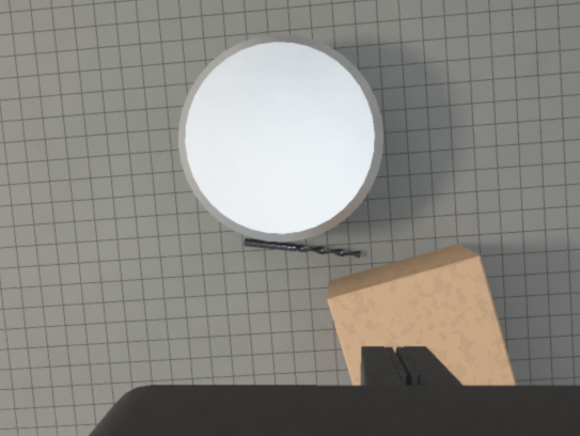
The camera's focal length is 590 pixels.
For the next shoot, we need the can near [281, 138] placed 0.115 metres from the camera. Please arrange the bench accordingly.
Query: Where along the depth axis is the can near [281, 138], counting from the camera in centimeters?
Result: 24.1 cm
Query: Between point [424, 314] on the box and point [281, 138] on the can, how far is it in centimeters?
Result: 9.1 cm
